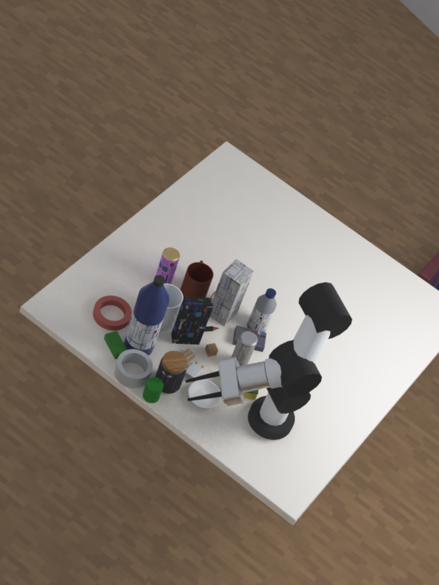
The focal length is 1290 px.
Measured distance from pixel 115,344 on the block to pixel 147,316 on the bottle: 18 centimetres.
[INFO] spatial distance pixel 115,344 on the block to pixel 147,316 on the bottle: 18 centimetres
